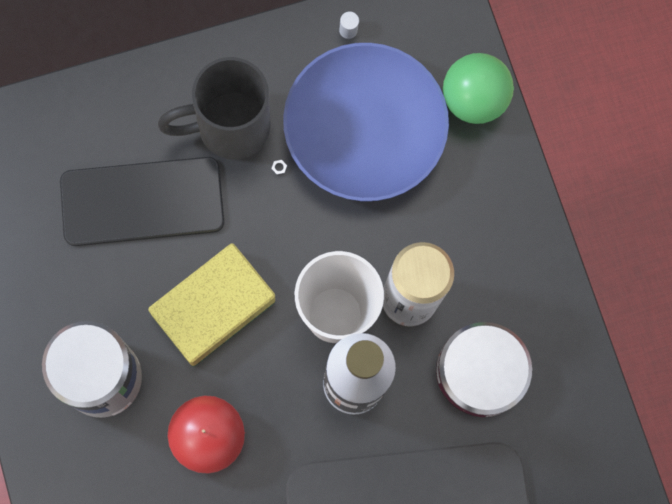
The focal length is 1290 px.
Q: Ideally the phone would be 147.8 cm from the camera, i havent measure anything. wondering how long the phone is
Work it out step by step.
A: Depth: about 123.6 cm
Edges: (61, 209), (221, 193)
Apparent size = sqrt((221 - 61)^2 + (209 - 193)^2) = 161 px
Real size = depth * apparent size / focal length = 123.6 * 161 / 1290 = 15.4 cm
